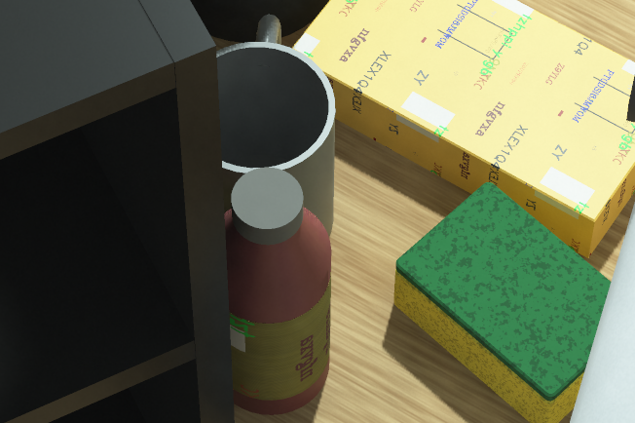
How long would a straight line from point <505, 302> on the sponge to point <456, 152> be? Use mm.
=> 88 millimeters.
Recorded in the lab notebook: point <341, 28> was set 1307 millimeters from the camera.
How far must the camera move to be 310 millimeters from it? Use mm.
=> 997 millimeters.
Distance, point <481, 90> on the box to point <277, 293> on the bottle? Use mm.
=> 191 millimeters.
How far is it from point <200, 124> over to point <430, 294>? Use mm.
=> 341 millimeters.
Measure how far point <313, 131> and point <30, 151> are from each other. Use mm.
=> 222 millimeters.
